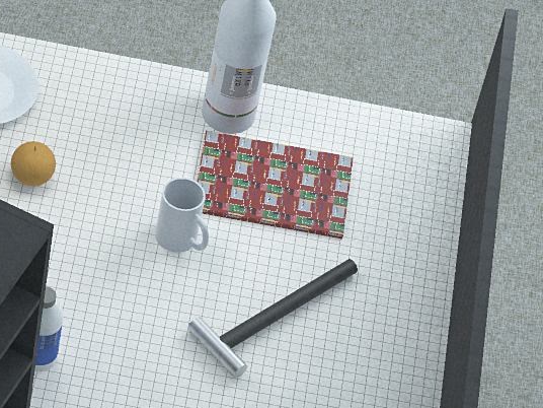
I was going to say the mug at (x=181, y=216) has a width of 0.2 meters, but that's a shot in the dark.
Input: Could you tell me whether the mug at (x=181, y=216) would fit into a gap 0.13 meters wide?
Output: yep
